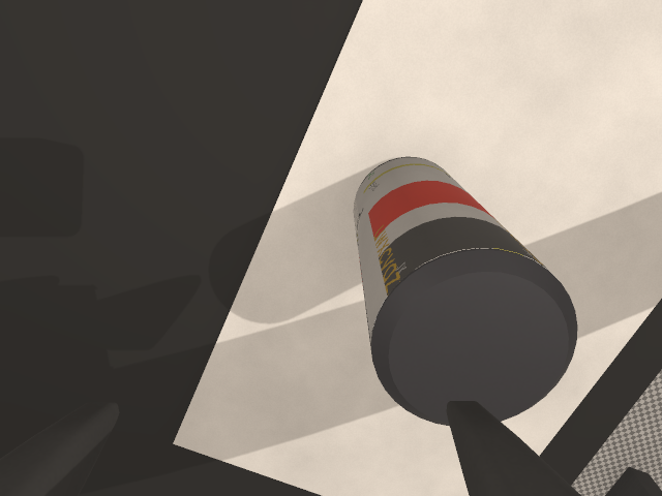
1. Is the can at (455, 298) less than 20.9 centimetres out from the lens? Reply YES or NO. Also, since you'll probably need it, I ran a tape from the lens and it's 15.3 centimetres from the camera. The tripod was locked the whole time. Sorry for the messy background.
YES
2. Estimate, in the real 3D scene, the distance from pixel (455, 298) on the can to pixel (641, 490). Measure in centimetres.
It comes to 200.8 centimetres.
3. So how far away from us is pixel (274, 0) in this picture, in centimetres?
The depth is 28.3 centimetres.
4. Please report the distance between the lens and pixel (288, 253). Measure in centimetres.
33.7 centimetres.
